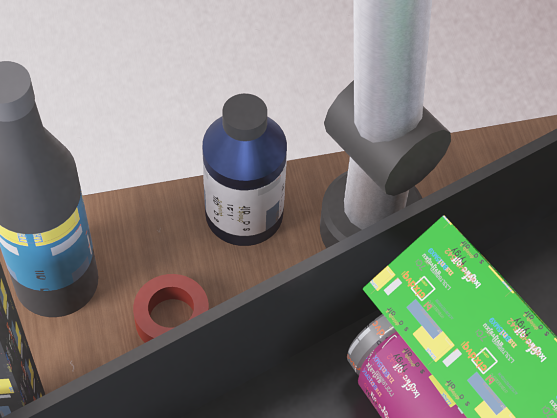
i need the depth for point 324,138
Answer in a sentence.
I'd estimate 73.6 inches.
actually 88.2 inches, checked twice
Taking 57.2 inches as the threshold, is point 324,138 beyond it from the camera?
yes
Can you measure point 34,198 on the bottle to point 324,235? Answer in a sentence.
It comes to 11 inches.
